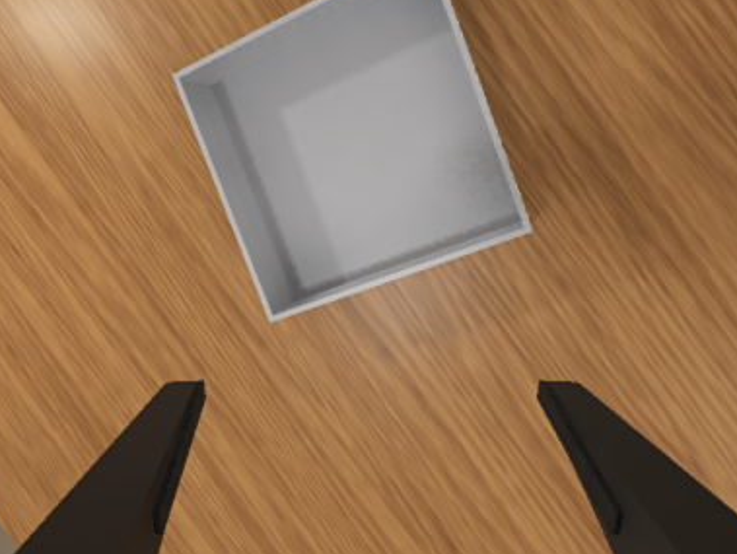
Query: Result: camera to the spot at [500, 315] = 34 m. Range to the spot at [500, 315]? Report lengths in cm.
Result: Roughly 33.9 centimeters. The 34 m figure must have the wrong number or unit.
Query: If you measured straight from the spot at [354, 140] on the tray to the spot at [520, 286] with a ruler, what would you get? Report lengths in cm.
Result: about 11.4 centimeters
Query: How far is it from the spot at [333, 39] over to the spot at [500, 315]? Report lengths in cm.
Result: about 16.7 centimeters
